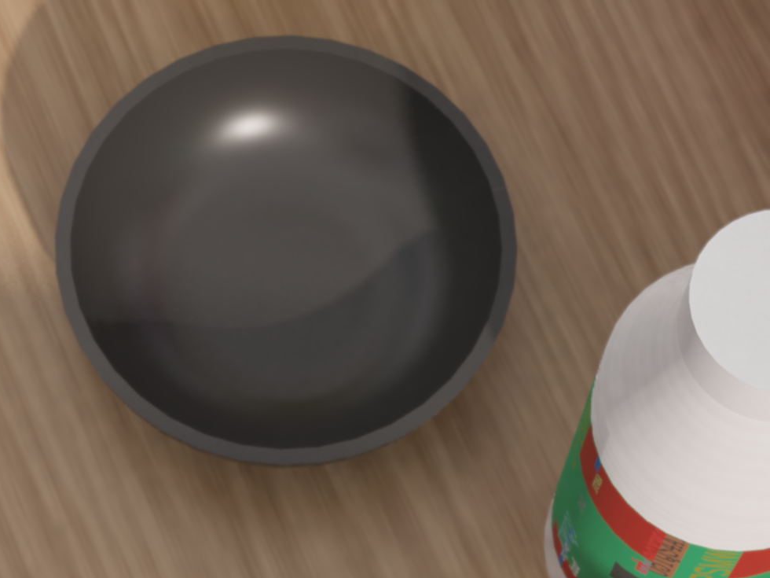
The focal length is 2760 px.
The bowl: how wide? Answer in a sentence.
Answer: The width of the bowl is 89 millimetres.
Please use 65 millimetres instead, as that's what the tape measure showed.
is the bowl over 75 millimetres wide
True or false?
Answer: False.
